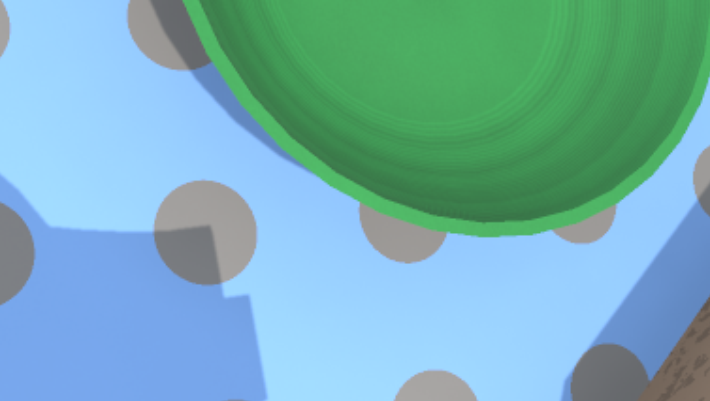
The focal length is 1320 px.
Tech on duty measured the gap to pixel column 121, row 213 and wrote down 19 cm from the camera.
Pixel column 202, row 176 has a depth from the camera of 20 cm.
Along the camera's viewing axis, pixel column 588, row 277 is 22 cm out.
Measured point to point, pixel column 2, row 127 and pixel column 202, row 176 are 3 cm apart.
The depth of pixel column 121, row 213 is 19 cm.
